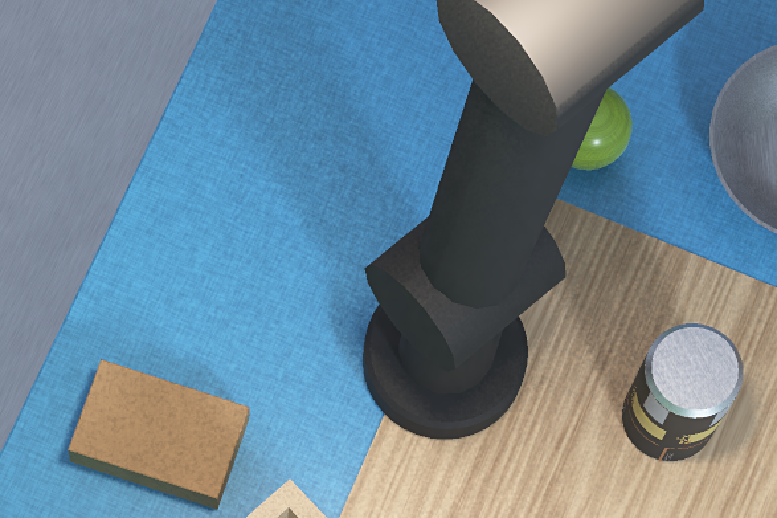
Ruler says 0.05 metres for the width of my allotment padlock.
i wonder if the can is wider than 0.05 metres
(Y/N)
Y
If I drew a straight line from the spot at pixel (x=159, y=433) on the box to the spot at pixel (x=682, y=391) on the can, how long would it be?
~0.36 metres
